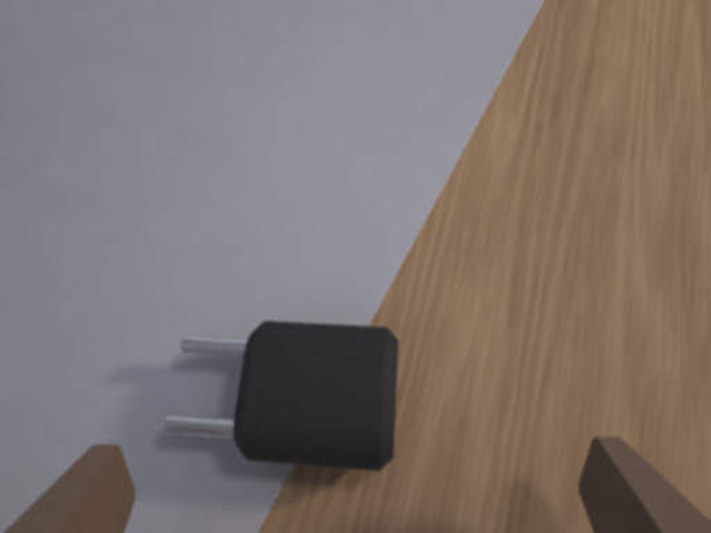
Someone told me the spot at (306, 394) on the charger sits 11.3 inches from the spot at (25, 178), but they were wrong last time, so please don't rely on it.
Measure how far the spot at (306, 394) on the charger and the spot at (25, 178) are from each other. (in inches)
4.7 inches
